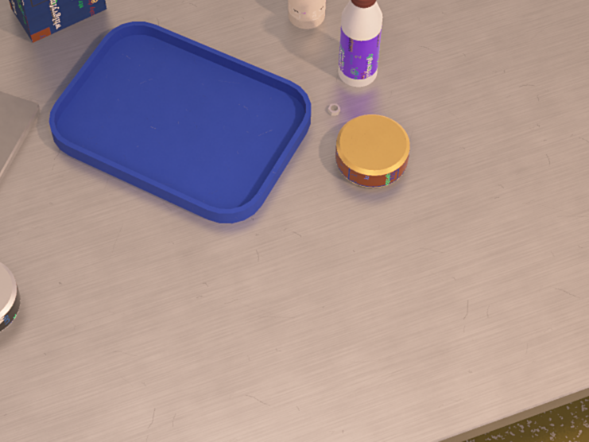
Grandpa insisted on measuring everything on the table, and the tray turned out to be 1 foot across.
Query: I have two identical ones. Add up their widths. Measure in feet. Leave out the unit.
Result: 2
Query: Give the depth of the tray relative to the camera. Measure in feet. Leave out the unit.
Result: 5.7
